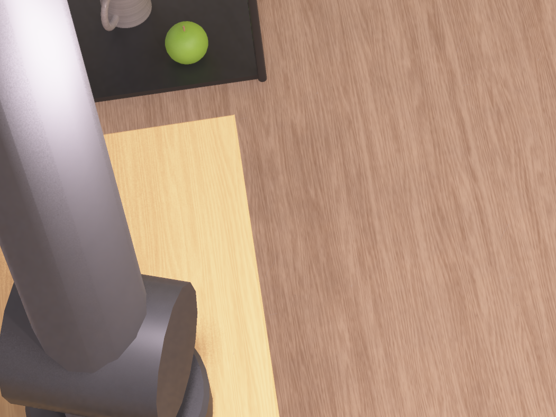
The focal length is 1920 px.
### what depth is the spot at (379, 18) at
roughly 9 ft

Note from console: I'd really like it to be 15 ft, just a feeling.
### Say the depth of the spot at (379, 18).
roughly 9 ft

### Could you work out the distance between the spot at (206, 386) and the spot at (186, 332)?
roughly 0.3 ft

